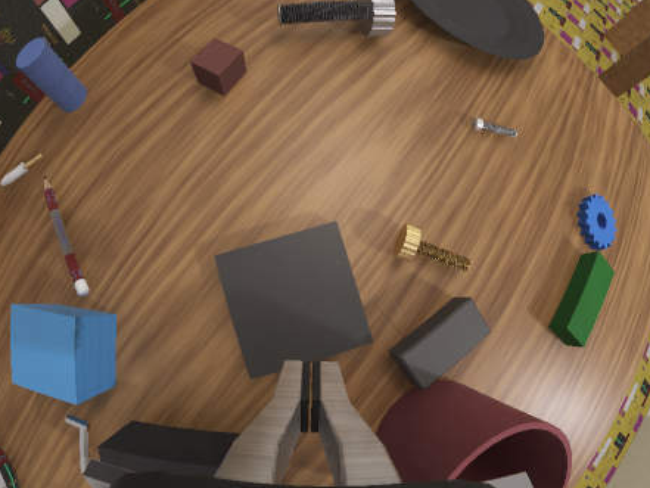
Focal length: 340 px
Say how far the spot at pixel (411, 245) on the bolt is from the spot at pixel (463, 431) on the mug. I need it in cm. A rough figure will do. 9 centimetres
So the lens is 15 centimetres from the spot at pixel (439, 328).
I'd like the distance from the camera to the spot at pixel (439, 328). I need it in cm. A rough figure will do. 15 centimetres
